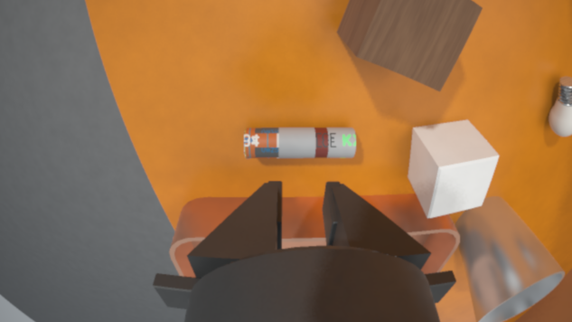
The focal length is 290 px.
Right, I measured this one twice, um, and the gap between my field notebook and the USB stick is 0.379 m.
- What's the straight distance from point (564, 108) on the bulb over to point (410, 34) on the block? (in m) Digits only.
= 0.167
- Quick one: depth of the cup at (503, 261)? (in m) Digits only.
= 0.172
